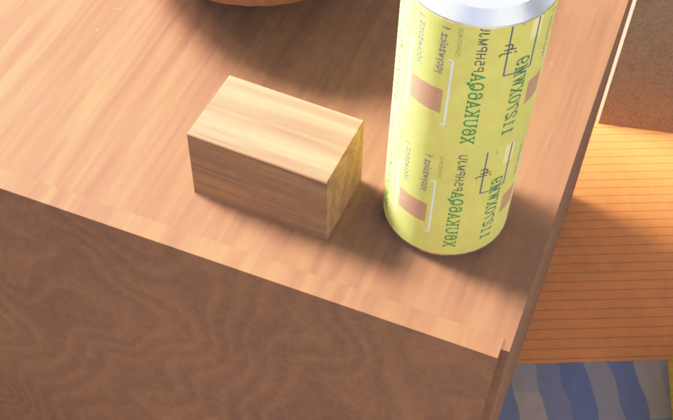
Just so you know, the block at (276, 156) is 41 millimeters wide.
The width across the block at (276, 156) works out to 41 millimeters.
